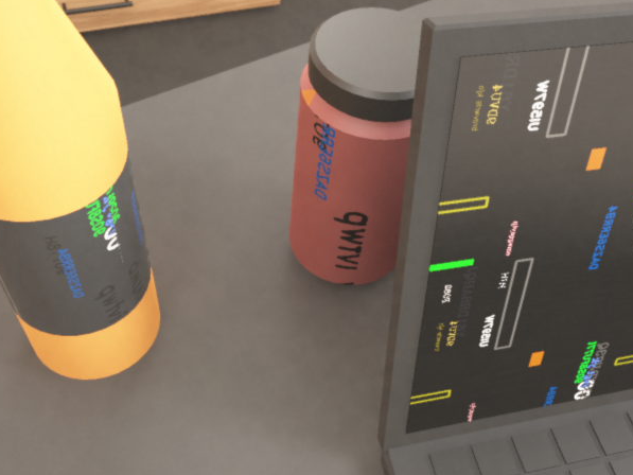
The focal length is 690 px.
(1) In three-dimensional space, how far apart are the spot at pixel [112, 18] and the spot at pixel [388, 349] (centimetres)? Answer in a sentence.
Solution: Measured point to point, the spot at pixel [112, 18] and the spot at pixel [388, 349] are 144.4 cm apart.
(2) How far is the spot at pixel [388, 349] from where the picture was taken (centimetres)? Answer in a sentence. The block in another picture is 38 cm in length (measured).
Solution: The distance from the camera to the spot at pixel [388, 349] is 26.6 cm.
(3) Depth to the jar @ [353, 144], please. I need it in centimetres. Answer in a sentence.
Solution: Along the camera's viewing axis, the jar @ [353, 144] is 27.4 cm out.
